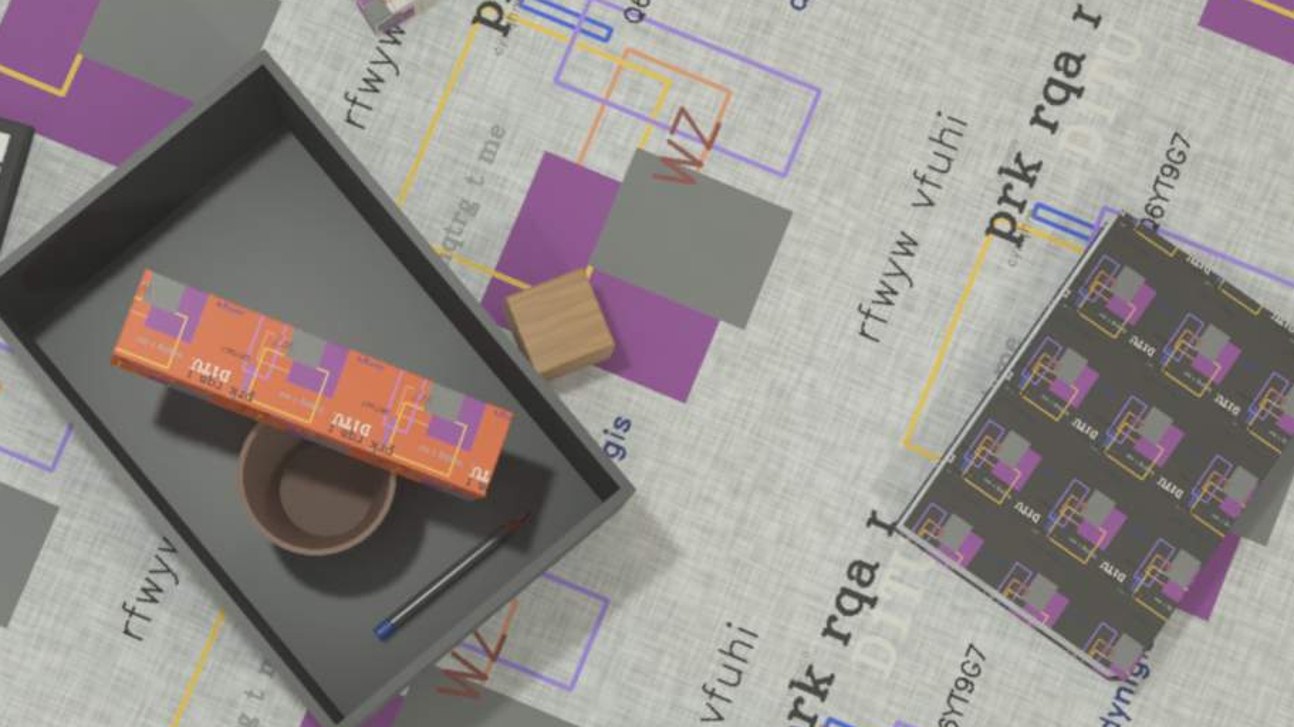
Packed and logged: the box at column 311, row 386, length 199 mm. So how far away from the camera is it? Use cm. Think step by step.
Actual span = 19.9 cm (from the question)
Edge pixels: (128, 316), (497, 458)
Span in the image = √((497 - 128)² + (458 - 316)²) = 395 px
Focal length ≈ 2150 px
Depth = focal length · actual span / span in the image = 2150 · 19.9 / 395 = 108.3 cm
